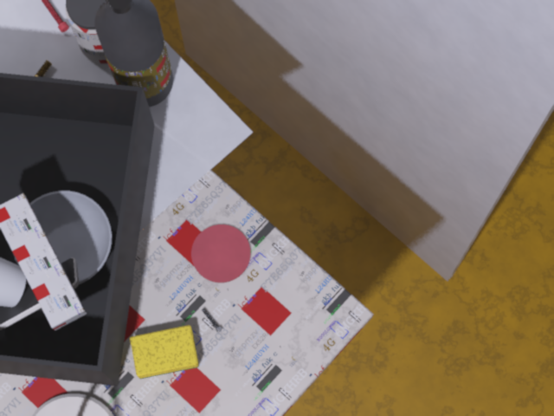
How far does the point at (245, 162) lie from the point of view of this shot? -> Close to 2.91 metres.
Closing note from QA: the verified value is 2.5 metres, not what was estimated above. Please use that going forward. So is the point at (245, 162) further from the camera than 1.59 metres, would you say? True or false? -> true
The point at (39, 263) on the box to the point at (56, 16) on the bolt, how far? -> 0.38 metres
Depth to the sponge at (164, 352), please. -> That's 1.61 metres.
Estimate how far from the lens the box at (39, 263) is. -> Depth: 1.54 metres.
